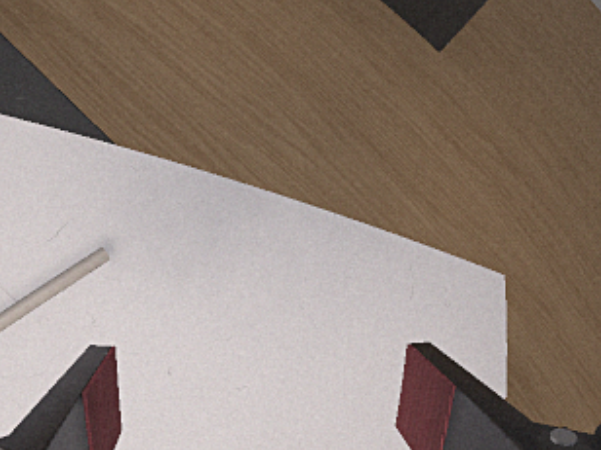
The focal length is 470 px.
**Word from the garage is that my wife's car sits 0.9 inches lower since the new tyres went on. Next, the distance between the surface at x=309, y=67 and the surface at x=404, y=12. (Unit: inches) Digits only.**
21.6

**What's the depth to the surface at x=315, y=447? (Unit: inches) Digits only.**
7.5

